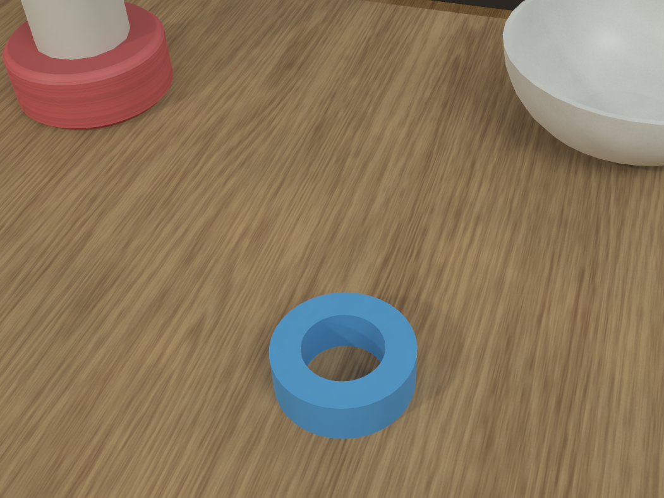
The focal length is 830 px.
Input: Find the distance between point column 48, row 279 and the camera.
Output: 37.2 centimetres
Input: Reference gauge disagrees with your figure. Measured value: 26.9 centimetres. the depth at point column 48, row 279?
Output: 26.9 centimetres
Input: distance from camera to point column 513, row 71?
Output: 28.6 centimetres
